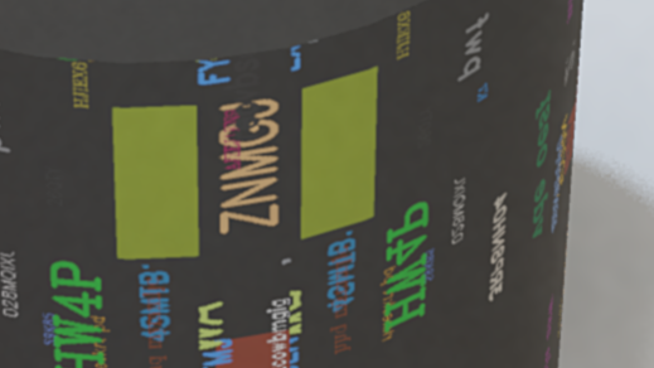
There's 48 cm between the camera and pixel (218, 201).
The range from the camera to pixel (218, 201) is 48 cm.
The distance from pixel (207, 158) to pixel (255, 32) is 2 cm.
